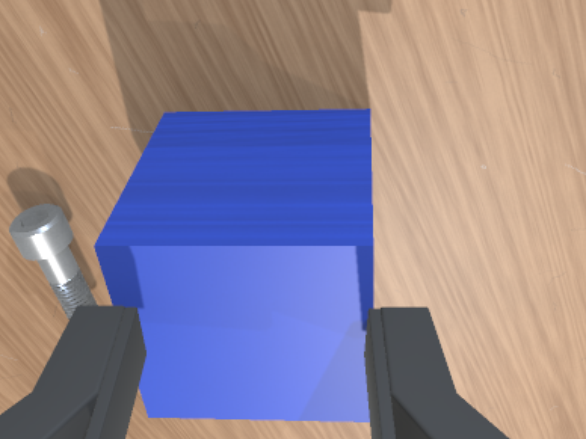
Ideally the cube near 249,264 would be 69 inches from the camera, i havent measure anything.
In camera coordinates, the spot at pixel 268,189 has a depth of 5.6 inches.
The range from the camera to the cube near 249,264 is 5.1 inches.
